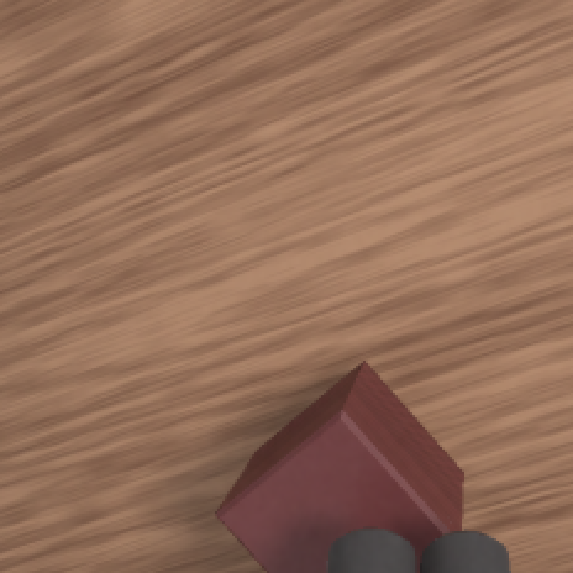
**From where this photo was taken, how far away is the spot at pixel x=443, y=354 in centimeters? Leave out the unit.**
15.6

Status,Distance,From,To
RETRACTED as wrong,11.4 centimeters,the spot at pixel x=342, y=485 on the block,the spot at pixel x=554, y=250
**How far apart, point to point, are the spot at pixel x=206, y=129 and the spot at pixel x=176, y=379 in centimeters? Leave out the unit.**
5

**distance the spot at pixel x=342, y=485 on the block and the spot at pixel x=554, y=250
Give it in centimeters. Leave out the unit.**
5.7

